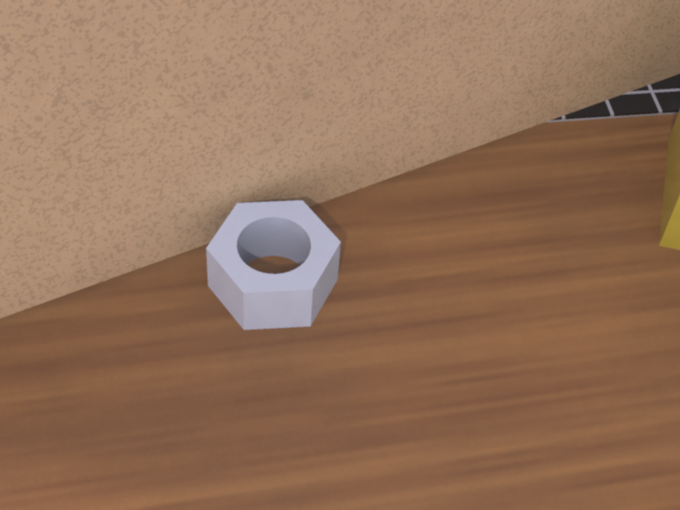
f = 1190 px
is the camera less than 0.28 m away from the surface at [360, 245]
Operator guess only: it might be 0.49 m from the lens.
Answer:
nope
